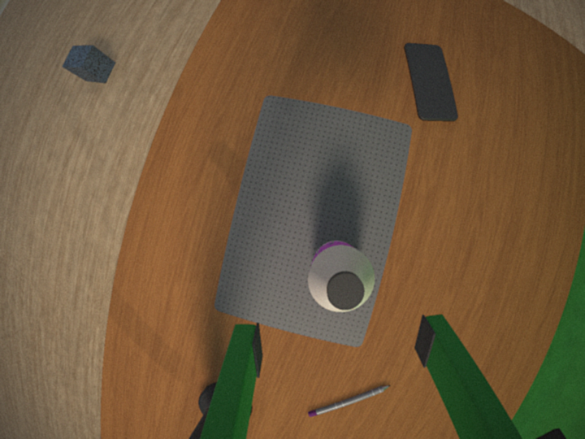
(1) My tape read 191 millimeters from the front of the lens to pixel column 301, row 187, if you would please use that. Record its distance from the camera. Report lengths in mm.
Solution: It's 191 millimeters.
